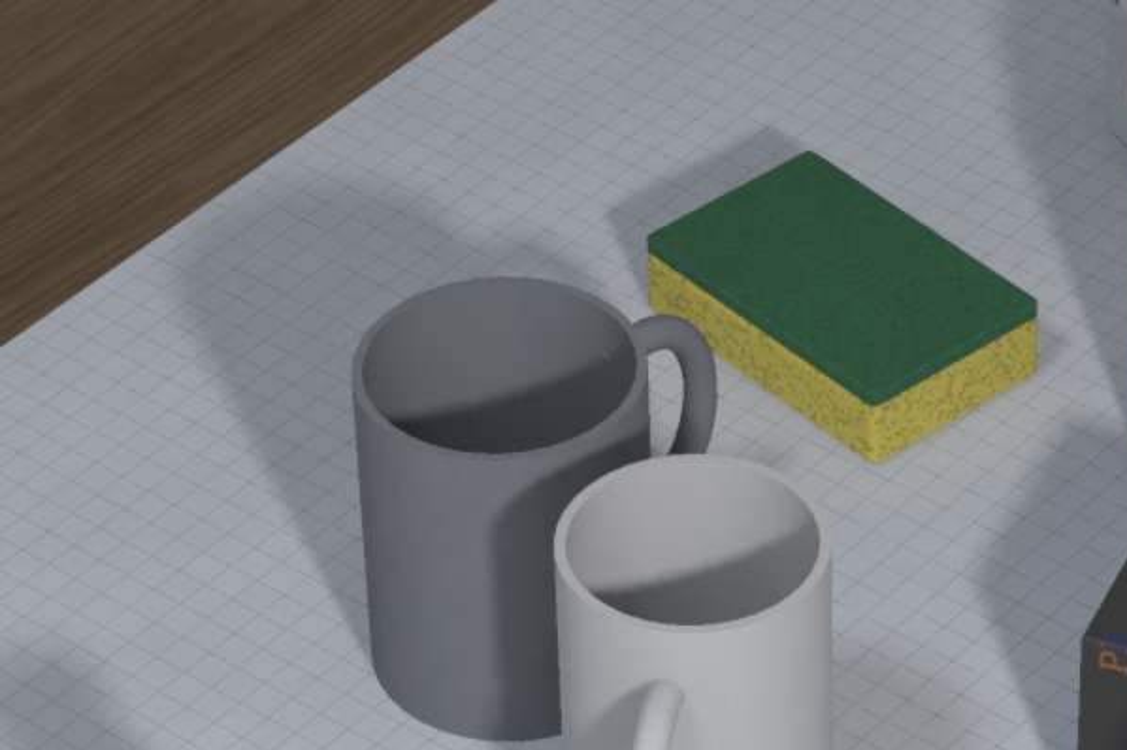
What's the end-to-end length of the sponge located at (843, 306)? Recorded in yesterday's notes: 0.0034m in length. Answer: Roughly 0.11m. The 0.0034m figure must have the wrong number or unit.
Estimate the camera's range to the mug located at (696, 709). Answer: 1.49m.
